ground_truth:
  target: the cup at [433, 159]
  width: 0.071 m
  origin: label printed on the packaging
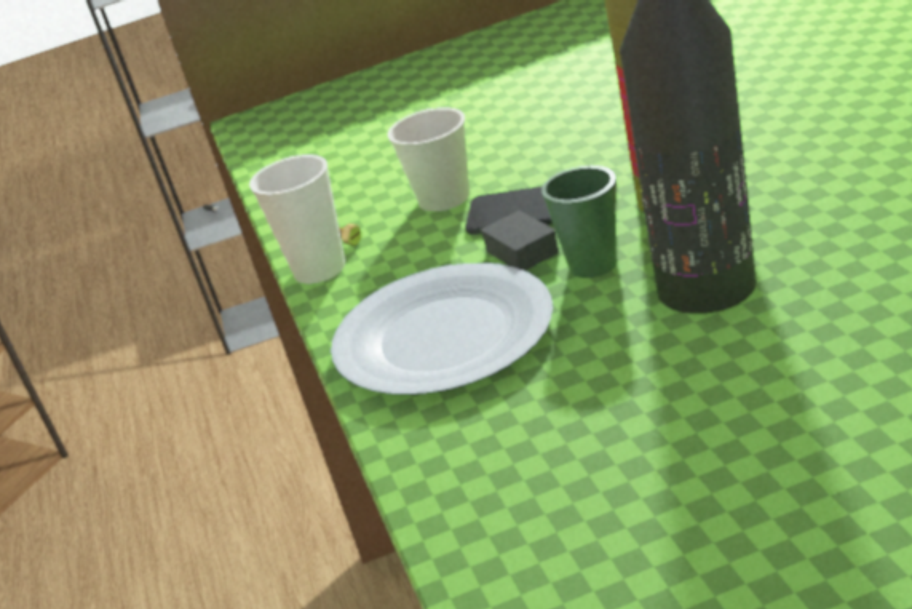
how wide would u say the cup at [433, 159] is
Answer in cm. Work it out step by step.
Physical span = 7.1 cm (as stated)
There's nothing to calculate: the width is 7.1 cm.
